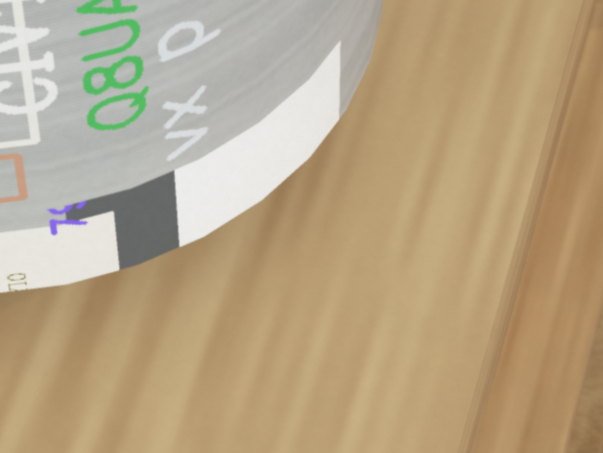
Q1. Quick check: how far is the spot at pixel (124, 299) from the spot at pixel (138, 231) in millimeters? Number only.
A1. 12

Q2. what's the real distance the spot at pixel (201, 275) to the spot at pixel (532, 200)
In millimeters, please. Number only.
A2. 39

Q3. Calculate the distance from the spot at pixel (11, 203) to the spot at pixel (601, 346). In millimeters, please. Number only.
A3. 425

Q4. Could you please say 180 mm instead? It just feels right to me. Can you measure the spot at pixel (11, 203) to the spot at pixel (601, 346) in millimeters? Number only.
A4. 425

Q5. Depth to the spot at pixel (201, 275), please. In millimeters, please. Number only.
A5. 259

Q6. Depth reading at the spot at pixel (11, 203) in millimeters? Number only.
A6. 239

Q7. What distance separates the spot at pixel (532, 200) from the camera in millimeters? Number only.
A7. 272

